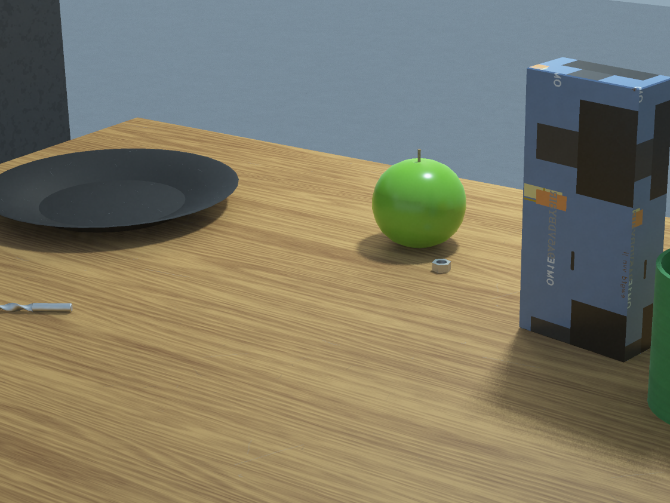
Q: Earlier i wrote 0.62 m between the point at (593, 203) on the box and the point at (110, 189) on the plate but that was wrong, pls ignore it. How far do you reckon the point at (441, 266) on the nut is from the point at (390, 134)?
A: 2.969 m
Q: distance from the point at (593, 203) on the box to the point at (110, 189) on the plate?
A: 0.523 m
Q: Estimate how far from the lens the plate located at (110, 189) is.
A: 1.348 m
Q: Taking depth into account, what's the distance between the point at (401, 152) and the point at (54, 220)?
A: 2.708 m
